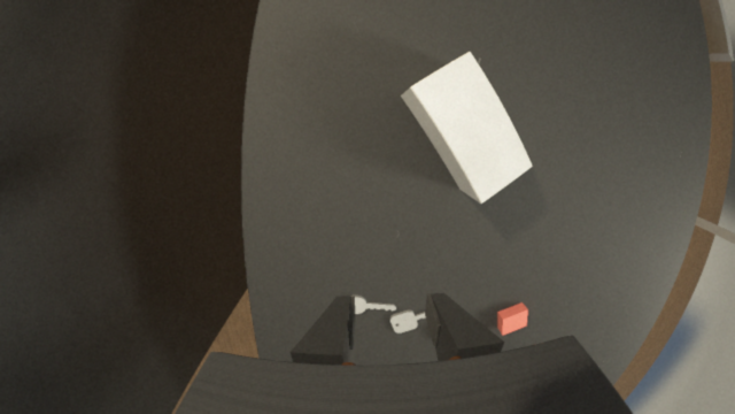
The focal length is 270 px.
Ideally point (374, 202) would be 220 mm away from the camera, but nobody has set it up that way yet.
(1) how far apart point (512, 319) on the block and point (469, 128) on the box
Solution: 212 mm
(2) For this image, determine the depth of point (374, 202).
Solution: 224 mm
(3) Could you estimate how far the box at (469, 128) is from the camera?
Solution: 164 mm
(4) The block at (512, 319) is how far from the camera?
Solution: 248 mm
